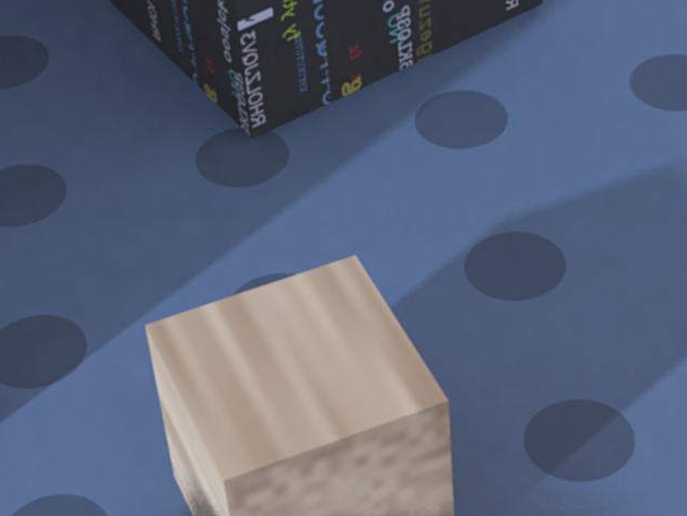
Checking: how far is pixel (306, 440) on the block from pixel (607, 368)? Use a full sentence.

The direct distance between pixel (306, 440) on the block and pixel (607, 368) works out to 6.9 cm.

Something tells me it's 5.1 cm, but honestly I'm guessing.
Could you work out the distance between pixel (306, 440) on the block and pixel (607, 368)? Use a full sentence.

The 3D distance between pixel (306, 440) on the block and pixel (607, 368) comes to 6.9 cm.

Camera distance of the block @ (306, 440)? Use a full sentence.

The camera sees the block @ (306, 440) at a depth of 26.6 cm.

